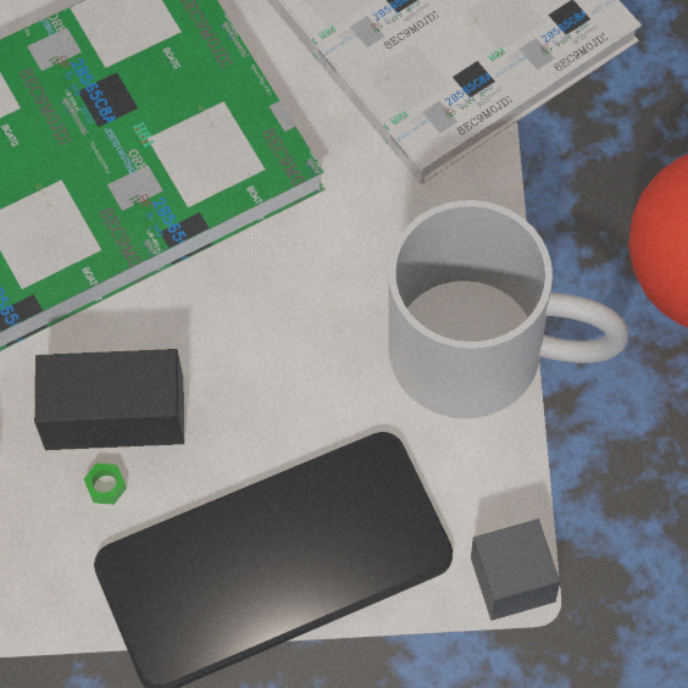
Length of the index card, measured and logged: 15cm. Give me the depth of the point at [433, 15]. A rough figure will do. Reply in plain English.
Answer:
Around 112cm.
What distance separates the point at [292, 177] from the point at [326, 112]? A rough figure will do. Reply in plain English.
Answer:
Close to 5cm.
